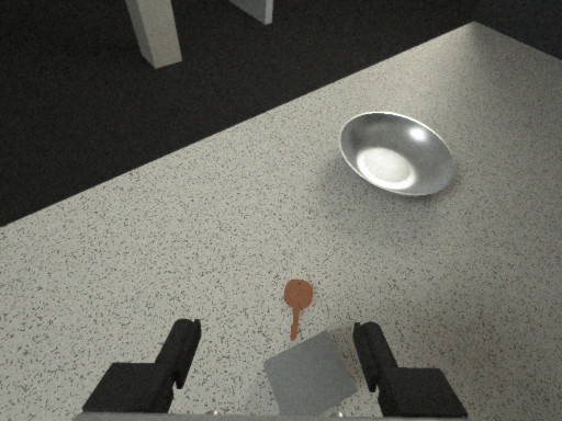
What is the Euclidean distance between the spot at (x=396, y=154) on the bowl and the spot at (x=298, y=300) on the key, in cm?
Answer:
25.5cm
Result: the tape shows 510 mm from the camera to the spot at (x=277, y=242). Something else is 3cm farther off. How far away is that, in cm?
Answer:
54cm
